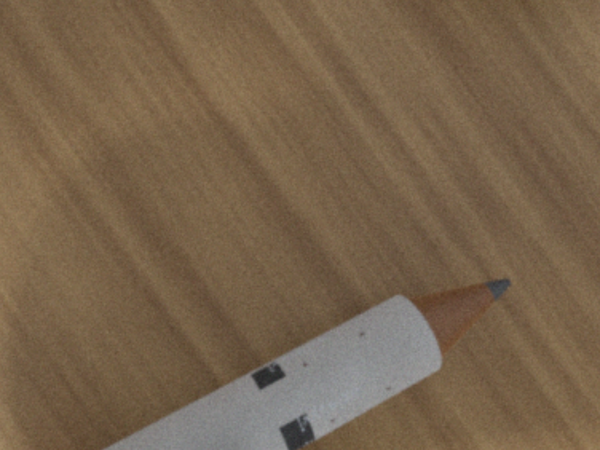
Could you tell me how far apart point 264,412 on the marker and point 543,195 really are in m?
0.09 meters.
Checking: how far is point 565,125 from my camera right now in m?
0.157 meters.
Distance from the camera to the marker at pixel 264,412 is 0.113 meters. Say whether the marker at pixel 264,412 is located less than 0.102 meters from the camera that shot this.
No.
